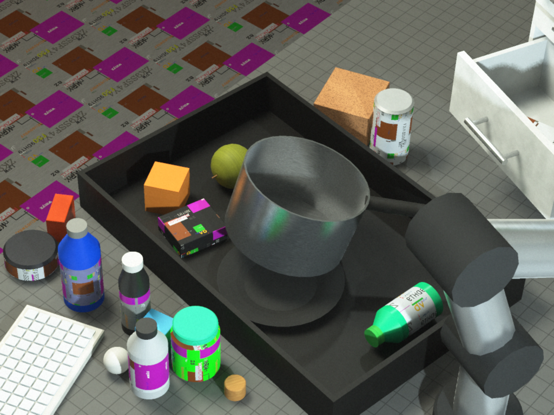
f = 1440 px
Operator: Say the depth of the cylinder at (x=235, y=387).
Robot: 2.05 m from the camera.
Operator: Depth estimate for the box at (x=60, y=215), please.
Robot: The camera is 2.26 m from the box at (x=60, y=215).
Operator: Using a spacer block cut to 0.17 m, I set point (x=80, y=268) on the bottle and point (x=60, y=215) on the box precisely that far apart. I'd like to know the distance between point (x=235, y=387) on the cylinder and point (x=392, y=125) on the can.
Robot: Straight line: 0.54 m.
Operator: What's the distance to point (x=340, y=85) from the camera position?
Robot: It's 2.42 m away.
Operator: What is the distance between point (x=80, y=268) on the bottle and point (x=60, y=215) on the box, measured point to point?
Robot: I get 0.17 m.
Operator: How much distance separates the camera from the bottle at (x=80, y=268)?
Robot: It's 2.06 m away.
